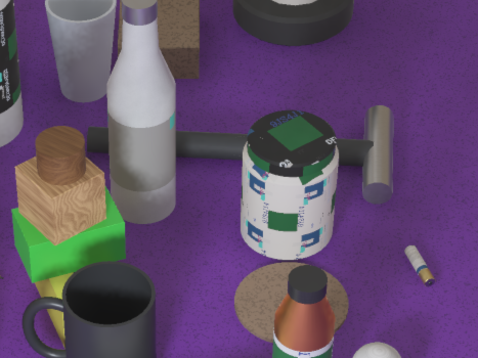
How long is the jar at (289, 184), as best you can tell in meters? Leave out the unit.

0.13

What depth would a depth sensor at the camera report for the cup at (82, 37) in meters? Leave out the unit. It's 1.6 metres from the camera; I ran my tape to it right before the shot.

1.6

